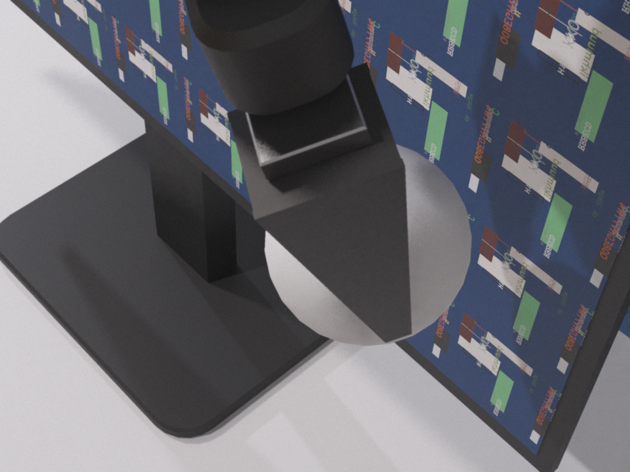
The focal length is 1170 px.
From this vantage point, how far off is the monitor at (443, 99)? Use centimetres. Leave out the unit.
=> 45.6
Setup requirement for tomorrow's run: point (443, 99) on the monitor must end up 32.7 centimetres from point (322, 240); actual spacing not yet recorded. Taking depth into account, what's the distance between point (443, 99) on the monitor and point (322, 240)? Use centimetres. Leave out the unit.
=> 20.3
